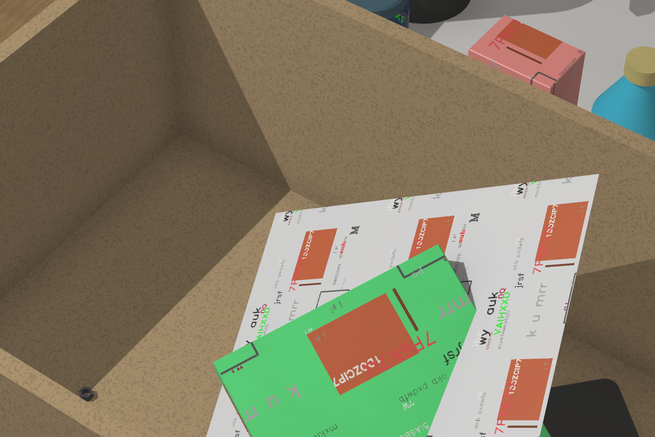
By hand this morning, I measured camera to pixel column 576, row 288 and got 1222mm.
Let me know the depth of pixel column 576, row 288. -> 1222mm
